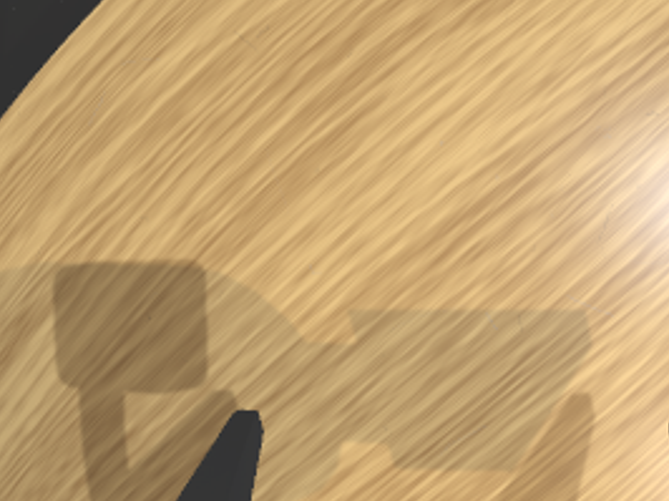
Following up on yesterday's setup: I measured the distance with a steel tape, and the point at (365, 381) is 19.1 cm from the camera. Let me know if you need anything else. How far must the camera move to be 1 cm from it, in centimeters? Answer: 18.1 cm.
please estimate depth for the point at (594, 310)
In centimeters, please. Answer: 17.7 cm.
